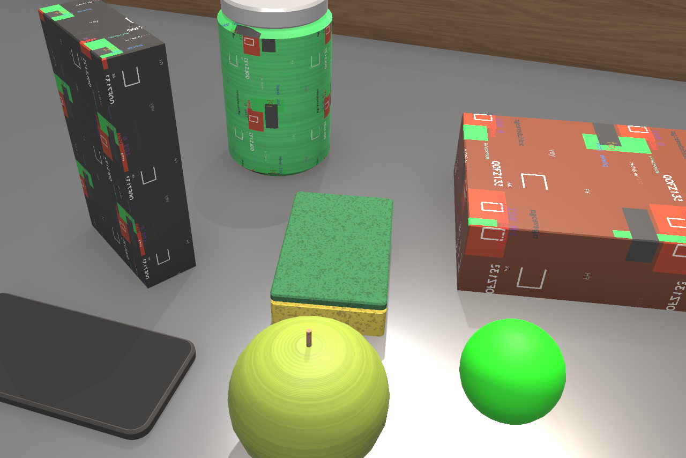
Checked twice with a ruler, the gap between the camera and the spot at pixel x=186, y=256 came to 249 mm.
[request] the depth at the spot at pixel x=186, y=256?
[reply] 249 mm
